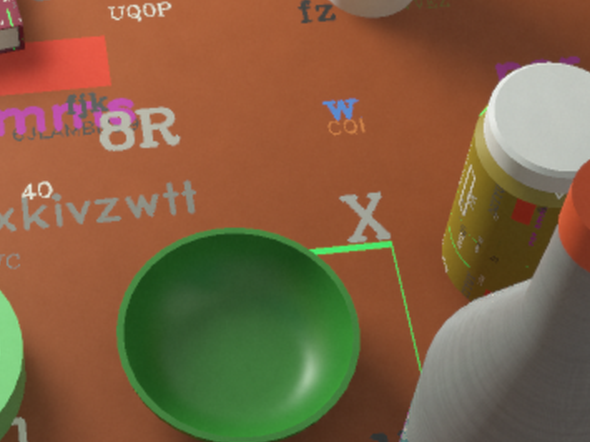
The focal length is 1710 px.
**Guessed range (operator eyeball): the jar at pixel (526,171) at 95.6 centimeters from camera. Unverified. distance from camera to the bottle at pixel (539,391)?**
50.6 centimeters

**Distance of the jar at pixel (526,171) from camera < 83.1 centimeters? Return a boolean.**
true

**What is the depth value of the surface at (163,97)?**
82.7 centimeters

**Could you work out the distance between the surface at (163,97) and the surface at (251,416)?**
17.5 centimeters

